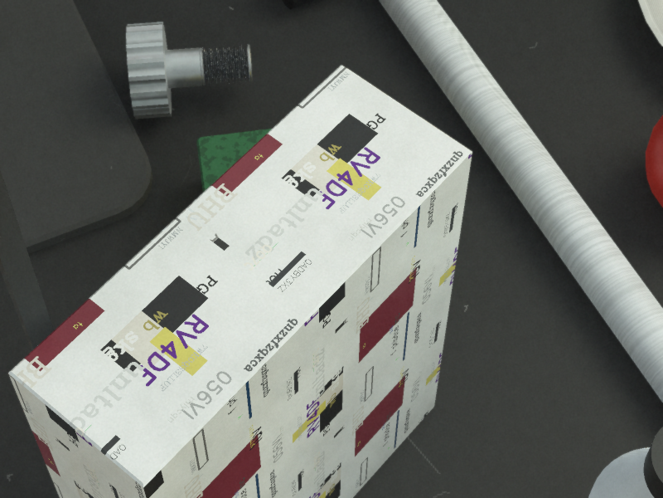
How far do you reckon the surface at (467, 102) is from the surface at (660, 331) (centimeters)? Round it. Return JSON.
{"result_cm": 16}
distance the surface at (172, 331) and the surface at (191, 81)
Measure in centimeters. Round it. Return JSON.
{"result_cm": 30}
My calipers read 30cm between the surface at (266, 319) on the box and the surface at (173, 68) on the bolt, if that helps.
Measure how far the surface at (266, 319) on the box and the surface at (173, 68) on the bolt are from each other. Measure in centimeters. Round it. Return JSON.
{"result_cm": 30}
